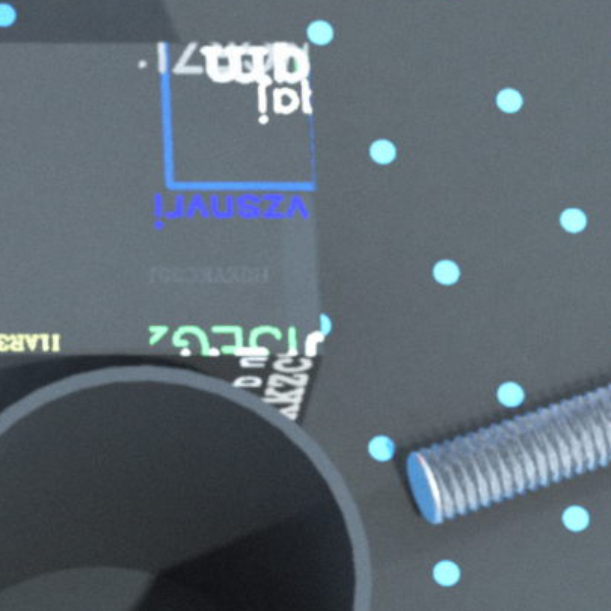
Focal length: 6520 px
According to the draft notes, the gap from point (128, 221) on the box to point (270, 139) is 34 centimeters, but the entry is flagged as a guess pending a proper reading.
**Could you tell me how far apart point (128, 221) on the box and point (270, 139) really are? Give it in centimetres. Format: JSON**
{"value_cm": 3}

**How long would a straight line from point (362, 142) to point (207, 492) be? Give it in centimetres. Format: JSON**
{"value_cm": 12}

